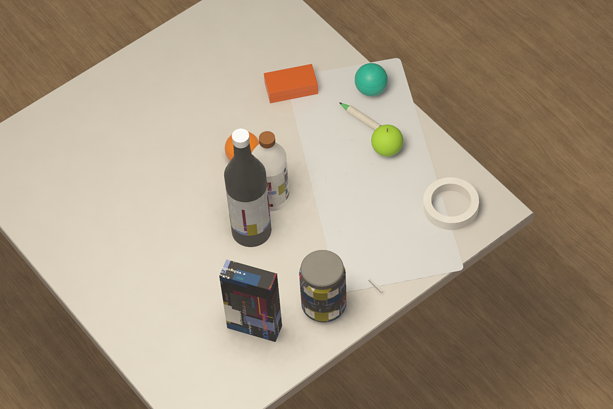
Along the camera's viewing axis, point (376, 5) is 4.13 meters out.
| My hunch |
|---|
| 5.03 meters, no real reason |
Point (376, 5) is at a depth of 4.13 meters.
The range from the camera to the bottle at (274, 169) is 2.94 meters.
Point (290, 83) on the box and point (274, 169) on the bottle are 0.3 meters apart.
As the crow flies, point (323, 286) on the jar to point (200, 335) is 0.26 meters.
